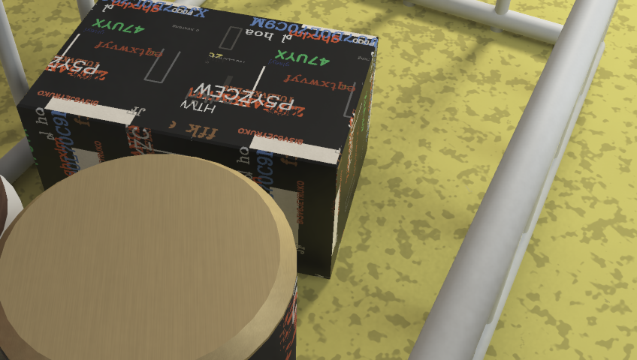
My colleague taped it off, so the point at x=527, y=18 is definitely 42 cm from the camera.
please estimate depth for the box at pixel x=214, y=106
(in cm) about 28.5 cm
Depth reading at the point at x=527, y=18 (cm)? 42 cm
